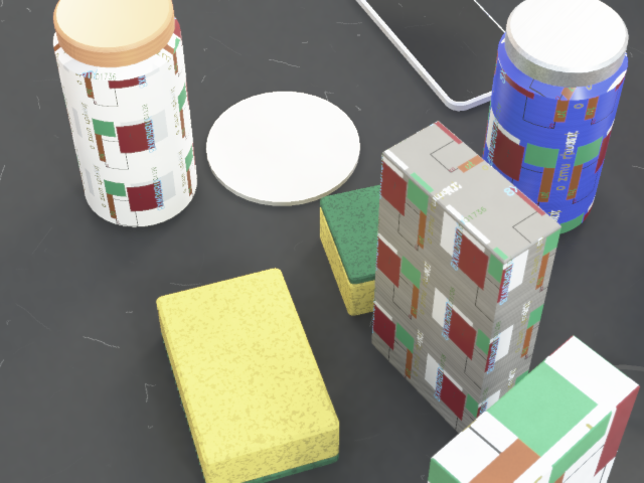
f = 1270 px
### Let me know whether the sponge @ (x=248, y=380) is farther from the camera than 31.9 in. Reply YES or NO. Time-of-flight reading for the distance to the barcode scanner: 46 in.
NO

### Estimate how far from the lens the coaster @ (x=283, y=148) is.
roughly 33.3 in

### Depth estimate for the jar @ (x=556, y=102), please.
roughly 27.8 in

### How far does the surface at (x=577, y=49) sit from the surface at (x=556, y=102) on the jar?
roughly 1.2 in

